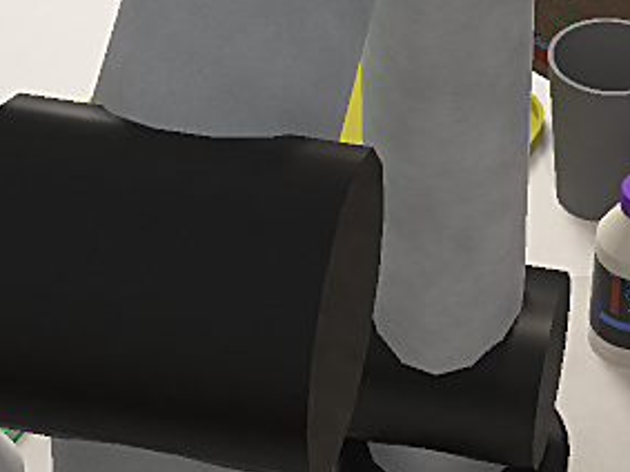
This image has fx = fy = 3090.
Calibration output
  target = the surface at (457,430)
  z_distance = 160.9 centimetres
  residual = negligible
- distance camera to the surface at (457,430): 160.9 centimetres
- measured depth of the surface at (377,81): 145.7 centimetres
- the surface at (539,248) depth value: 186.2 centimetres
